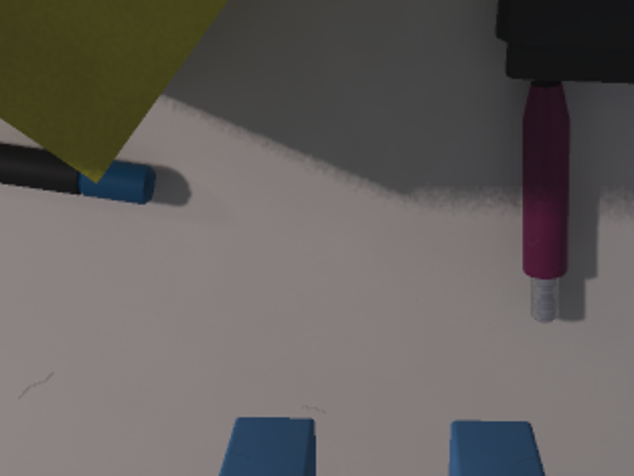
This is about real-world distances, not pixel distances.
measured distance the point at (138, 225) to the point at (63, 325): 2.9 cm
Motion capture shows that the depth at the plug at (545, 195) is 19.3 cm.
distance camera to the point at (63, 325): 22.2 cm
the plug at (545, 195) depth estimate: 19.3 cm
